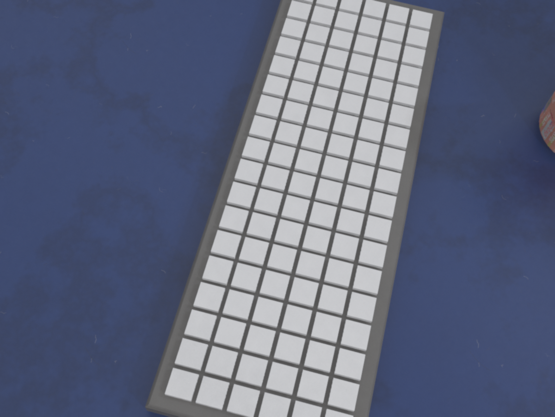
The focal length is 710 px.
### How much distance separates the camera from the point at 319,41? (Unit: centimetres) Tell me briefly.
The camera is separated from the point at 319,41 by 54.9cm.

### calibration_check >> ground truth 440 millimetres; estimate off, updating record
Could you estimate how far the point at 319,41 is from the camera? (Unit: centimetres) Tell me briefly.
The camera is separated from the point at 319,41 by 44cm.

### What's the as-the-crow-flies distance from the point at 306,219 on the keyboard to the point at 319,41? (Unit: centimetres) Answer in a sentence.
A straight line from the point at 306,219 on the keyboard to the point at 319,41 would be 12.2cm long.

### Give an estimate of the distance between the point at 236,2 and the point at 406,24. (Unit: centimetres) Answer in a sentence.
Measured in 3D, the distance from the point at 236,2 to the point at 406,24 is 11.2cm.

